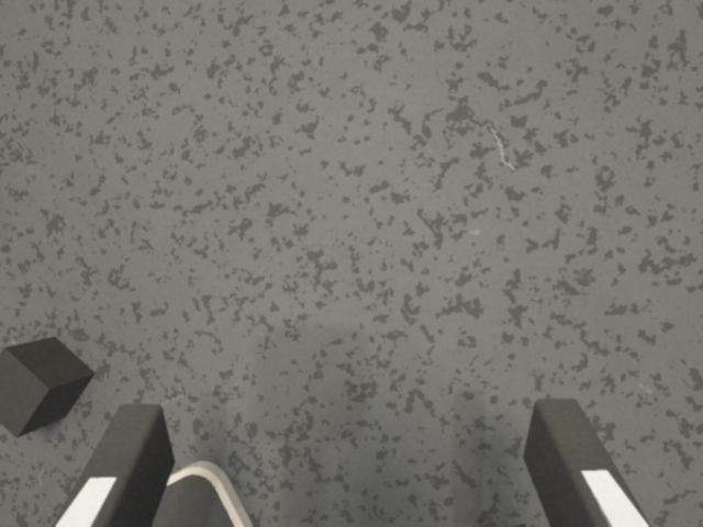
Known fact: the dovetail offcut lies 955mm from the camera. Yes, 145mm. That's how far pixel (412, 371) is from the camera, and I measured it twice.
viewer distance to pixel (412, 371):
145mm.
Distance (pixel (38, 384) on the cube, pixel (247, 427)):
63mm.
